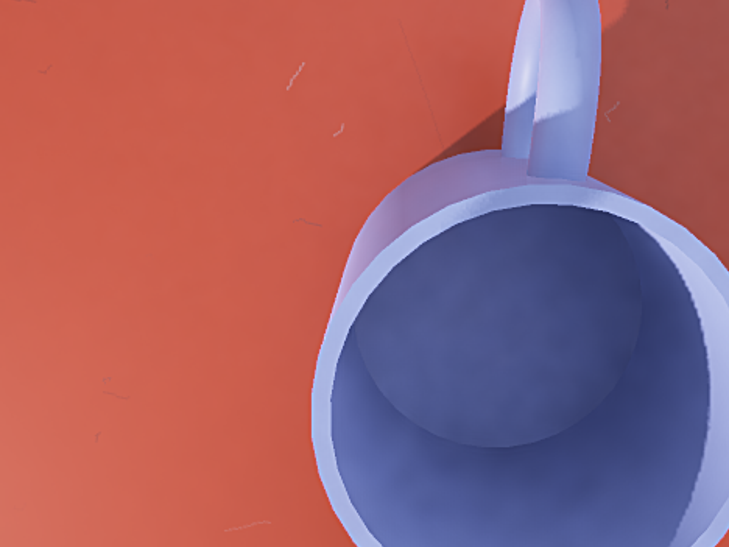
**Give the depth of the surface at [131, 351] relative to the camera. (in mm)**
238 millimeters or so.

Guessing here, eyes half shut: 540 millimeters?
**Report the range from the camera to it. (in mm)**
I'd say 238 millimeters.

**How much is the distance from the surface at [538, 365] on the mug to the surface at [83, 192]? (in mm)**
That's roughly 111 millimeters.

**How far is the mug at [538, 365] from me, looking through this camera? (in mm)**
Looks like 231 millimeters.

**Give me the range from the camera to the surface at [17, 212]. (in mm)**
233 millimeters, roughly.

